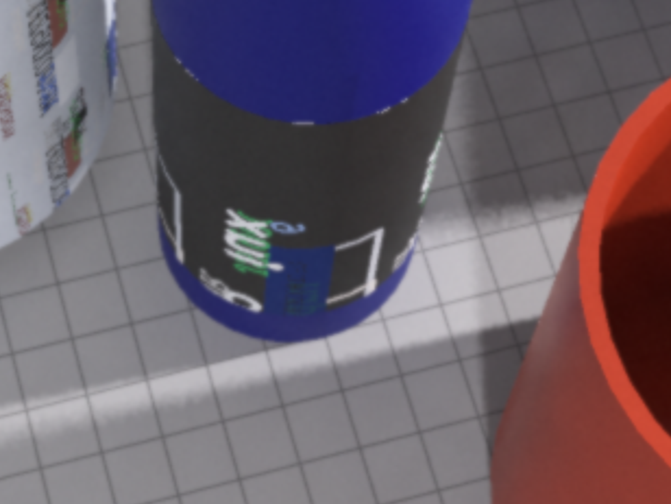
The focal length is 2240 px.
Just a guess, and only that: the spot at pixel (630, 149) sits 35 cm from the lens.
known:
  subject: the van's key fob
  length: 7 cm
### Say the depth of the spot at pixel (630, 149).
Close to 34 cm.

